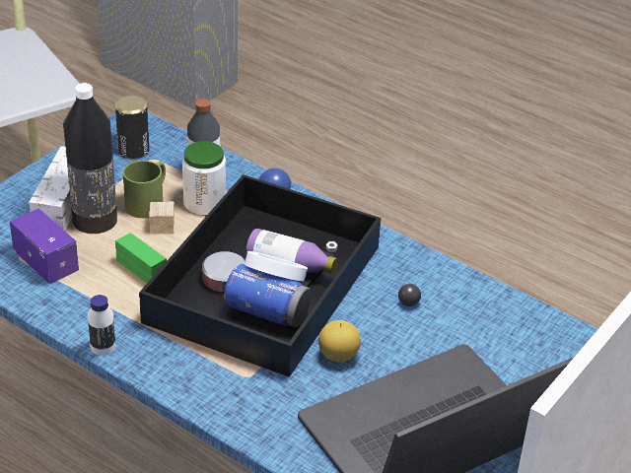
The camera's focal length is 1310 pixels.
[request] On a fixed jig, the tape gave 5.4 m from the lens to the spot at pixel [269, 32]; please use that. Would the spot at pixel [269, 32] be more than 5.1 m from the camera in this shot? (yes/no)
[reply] Yes.
